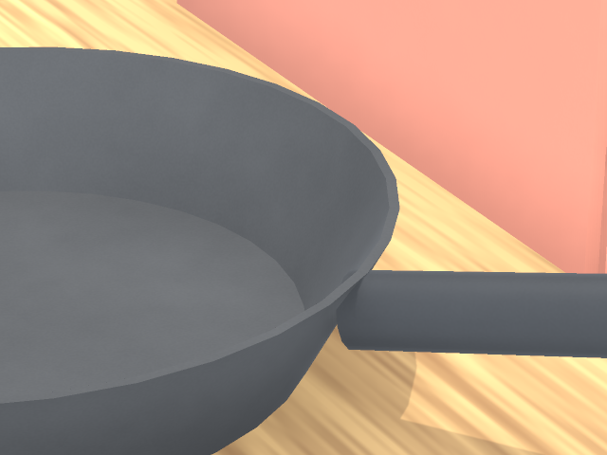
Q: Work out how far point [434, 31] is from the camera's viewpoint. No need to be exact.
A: 72 centimeters
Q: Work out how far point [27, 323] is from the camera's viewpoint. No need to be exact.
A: 64 centimeters
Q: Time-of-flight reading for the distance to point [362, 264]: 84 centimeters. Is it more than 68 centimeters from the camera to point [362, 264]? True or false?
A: true
